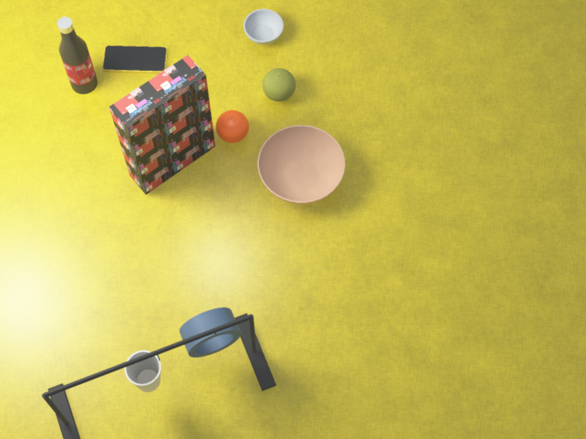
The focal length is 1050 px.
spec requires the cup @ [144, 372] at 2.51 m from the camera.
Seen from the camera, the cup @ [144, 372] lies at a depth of 1.98 m.
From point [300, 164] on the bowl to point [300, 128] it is 0.08 m.
